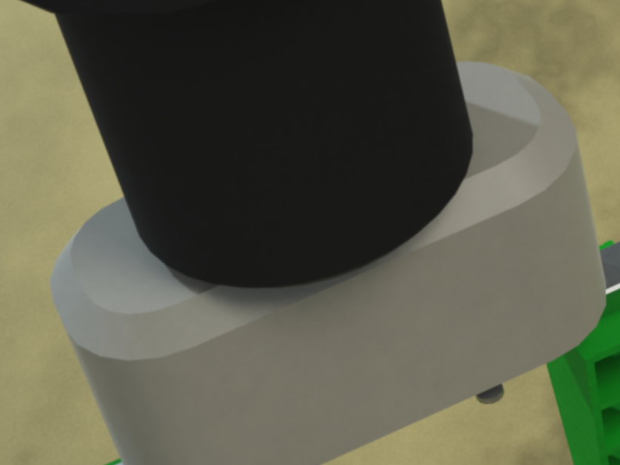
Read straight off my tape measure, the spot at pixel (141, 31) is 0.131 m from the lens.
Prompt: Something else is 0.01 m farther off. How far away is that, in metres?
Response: 0.141 m

